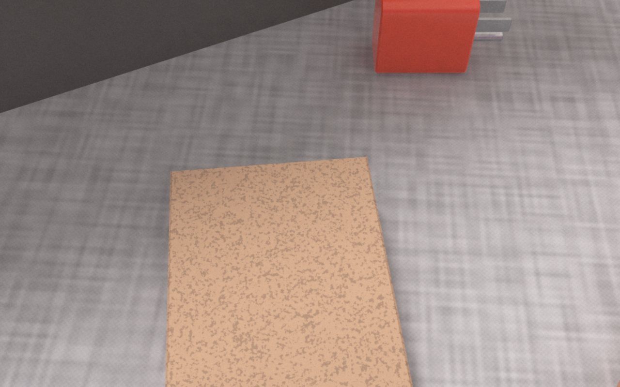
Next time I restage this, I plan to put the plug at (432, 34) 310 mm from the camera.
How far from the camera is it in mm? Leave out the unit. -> 297
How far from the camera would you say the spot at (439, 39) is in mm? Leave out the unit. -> 300
